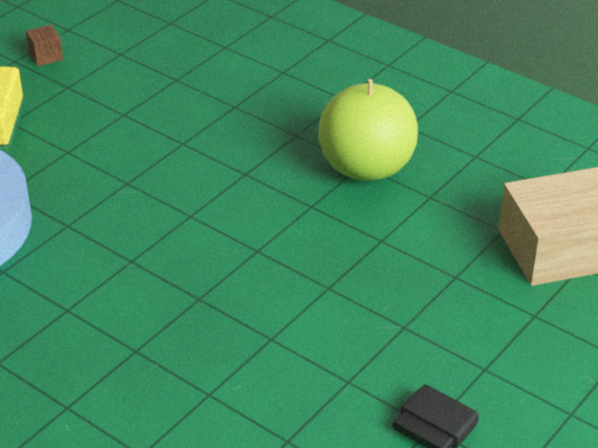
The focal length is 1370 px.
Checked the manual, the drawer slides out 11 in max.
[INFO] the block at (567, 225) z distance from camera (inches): 30
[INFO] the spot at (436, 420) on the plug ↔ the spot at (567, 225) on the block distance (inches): 6
